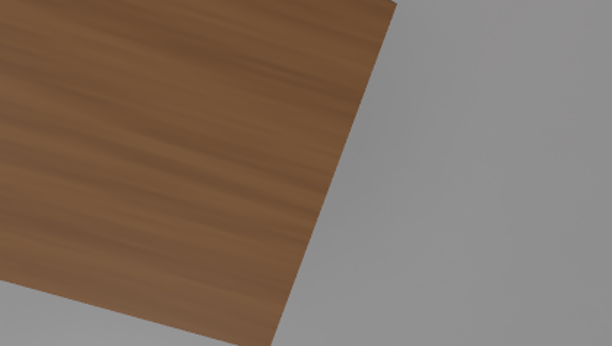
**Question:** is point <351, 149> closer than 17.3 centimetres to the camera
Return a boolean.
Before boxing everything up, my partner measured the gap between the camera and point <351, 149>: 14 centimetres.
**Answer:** true

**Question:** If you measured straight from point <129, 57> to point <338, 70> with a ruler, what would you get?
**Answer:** Straight line: 2.6 centimetres.

